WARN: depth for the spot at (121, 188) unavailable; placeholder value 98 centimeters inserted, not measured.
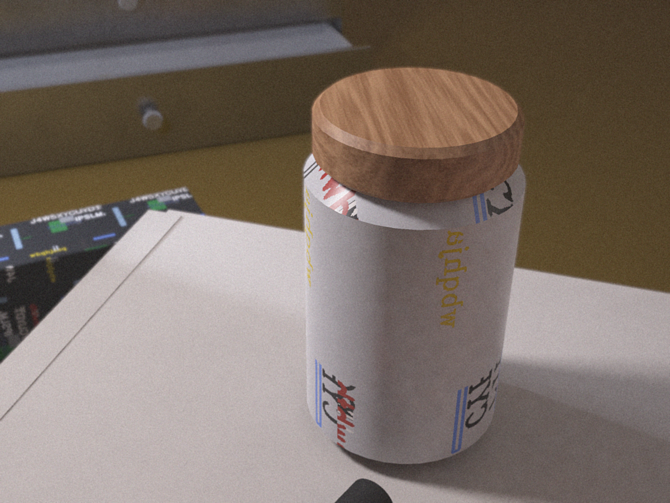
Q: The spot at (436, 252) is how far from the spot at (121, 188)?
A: 109.9 centimeters
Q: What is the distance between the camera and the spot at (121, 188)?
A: 126.5 centimeters
